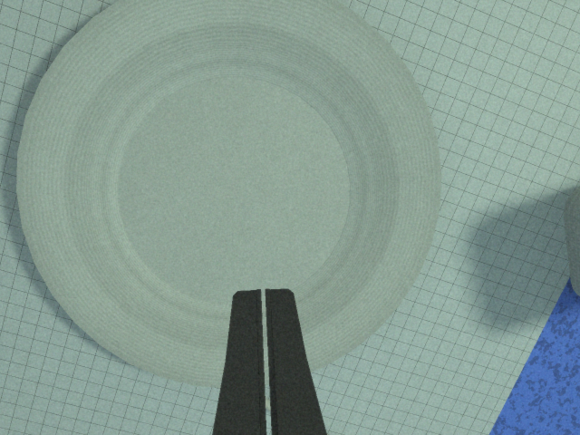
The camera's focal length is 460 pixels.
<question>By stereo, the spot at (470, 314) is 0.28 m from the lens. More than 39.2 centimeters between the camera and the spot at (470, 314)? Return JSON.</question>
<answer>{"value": false}</answer>
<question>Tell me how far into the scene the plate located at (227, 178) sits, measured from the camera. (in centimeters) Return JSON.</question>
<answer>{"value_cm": 24}</answer>
